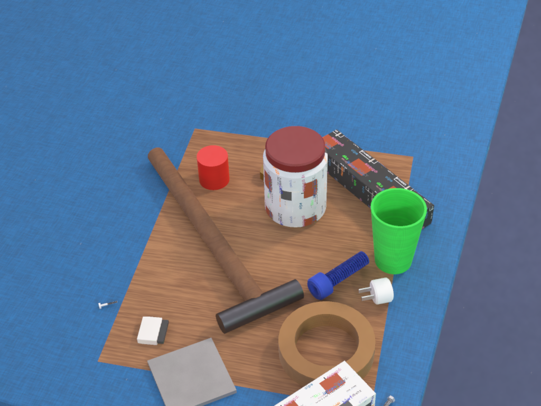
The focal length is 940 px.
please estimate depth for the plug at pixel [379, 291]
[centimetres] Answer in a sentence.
The camera is separated from the plug at pixel [379, 291] by 116.1 cm.

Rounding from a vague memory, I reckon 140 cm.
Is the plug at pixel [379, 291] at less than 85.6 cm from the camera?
no

